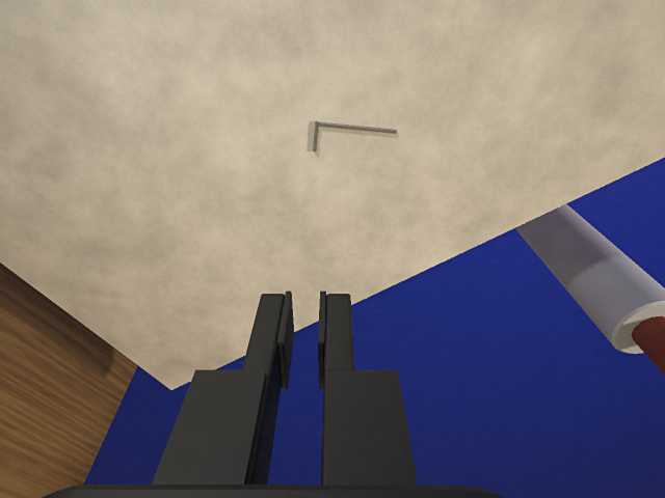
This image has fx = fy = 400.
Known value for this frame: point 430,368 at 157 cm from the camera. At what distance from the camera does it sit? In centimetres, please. 157 cm
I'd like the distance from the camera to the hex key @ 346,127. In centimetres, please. 37.7 cm
